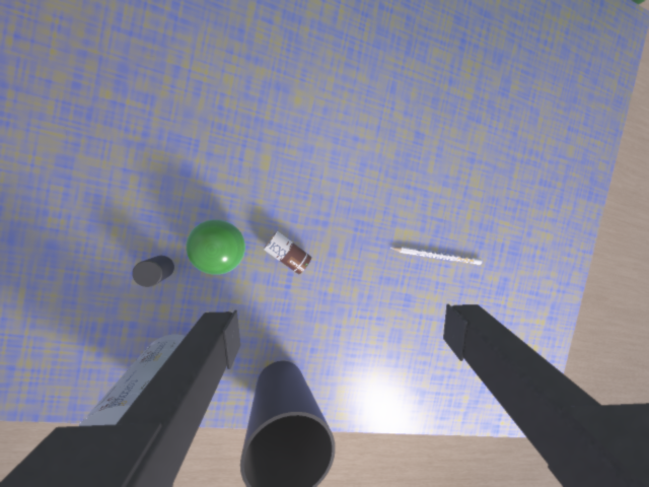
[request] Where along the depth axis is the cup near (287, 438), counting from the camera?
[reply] 0.292m
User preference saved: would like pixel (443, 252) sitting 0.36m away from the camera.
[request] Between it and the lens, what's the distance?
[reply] 0.378m
